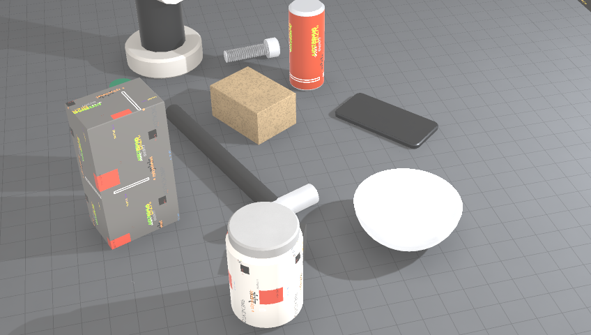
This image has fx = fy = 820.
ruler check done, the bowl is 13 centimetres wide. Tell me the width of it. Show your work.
True size = 13.0 cm (given)
No estimate is needed, so the answer is 13.0 cm.
